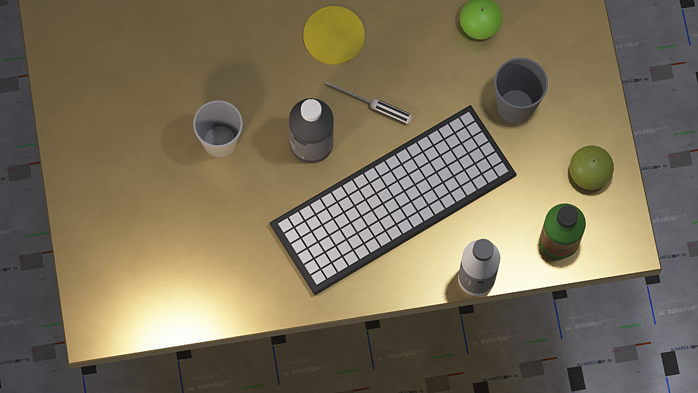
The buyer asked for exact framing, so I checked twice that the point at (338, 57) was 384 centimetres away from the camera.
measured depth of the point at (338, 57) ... 384 centimetres
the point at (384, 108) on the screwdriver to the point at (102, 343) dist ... 55 centimetres
